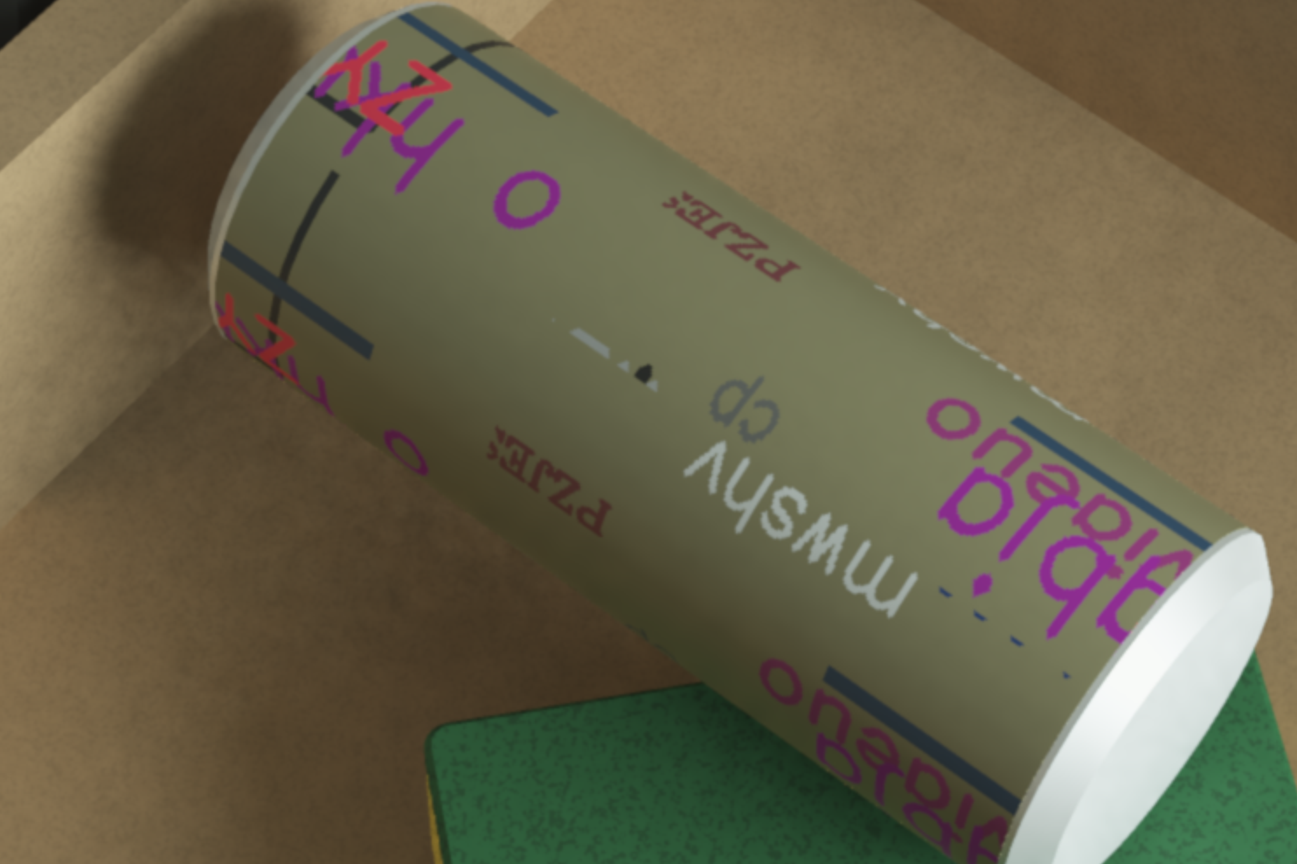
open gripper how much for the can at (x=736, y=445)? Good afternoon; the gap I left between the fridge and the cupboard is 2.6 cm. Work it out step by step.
Depth: about 46.2 cm
Endpoints: (607, 613), (842, 261)
Apparent size = sqrt((842 - 607)^2 + (613 - 261)^2) = 423 px
Focal length: about 3780 px
True size = depth * apparent size / focal length = 46.2 * 423 / 3780 = 5.2 cm
